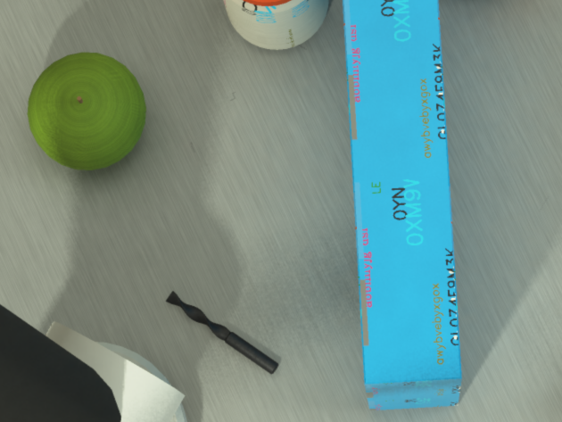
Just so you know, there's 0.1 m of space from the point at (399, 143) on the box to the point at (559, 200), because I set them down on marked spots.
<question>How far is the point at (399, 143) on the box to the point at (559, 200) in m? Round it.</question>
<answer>0.1 m</answer>
